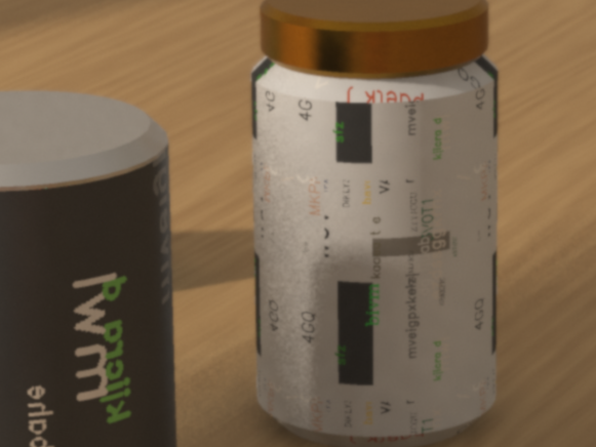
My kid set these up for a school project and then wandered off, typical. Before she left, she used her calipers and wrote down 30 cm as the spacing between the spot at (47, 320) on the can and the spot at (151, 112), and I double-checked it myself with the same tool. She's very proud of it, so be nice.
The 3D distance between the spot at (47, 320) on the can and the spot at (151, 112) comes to 30 cm.
